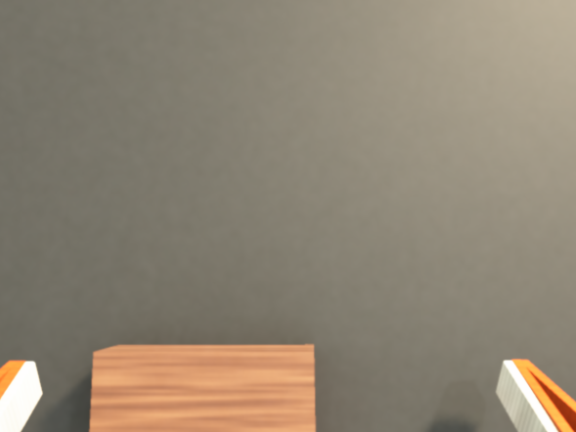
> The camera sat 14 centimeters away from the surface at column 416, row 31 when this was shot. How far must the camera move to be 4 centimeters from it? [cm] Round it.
10 centimeters
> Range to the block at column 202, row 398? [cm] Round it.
11 centimeters
